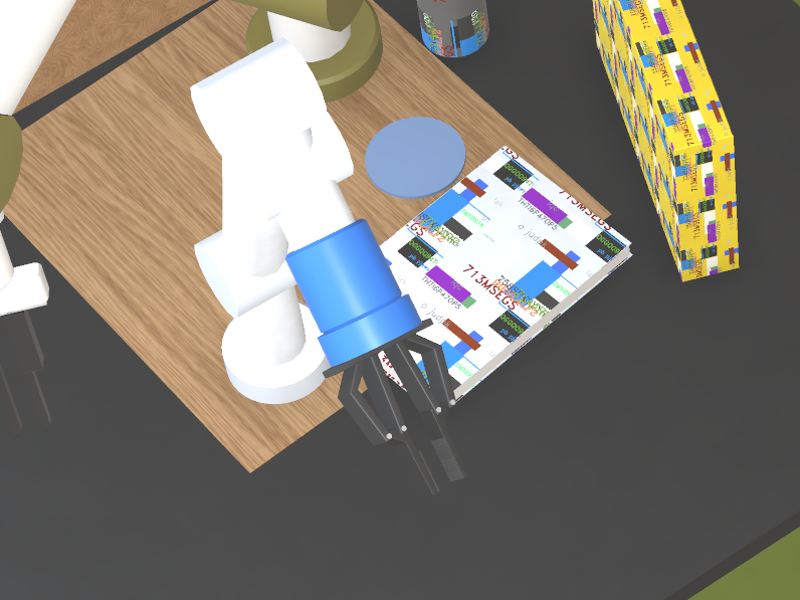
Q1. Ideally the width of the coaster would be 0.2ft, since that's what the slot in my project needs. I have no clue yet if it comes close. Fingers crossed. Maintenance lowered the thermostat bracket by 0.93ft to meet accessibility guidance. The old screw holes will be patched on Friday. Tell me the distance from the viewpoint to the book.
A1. The distance between the lens and the book is 10.1ft.

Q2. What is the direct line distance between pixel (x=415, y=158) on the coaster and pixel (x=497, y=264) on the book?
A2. Straight-line distance, pixel (x=415, y=158) on the coaster to pixel (x=497, y=264) on the book: 0.5ft.

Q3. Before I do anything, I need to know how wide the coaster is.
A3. In reality, the coaster is 0.3ft wide.

